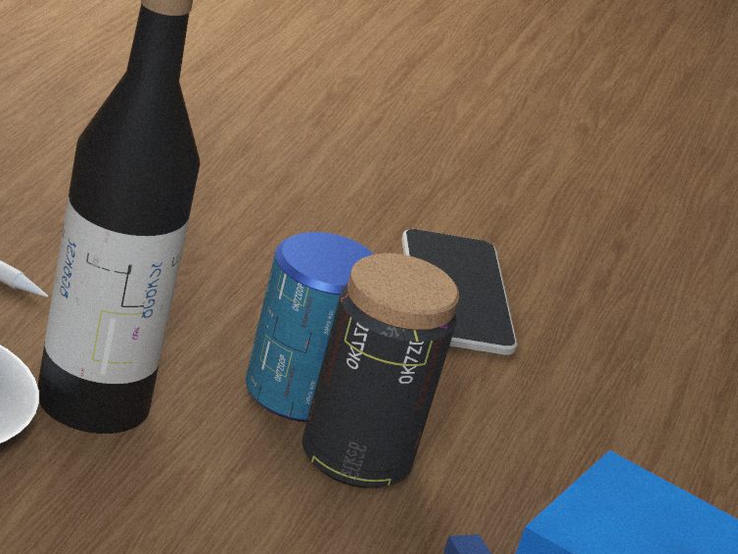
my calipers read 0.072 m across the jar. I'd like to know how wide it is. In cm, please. 7.2 centimeters wide.
